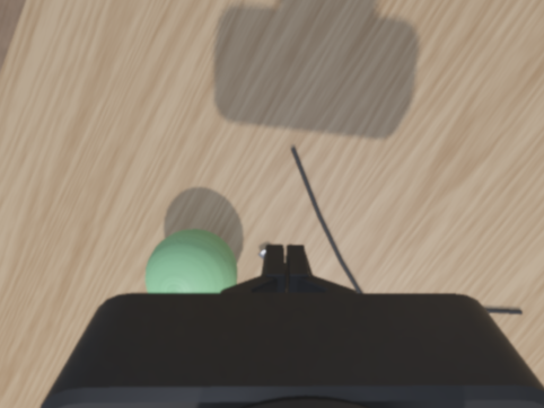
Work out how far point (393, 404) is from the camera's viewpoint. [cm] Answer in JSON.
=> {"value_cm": 8.5}
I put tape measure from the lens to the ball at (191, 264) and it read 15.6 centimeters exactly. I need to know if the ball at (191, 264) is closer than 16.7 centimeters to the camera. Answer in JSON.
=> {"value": true}
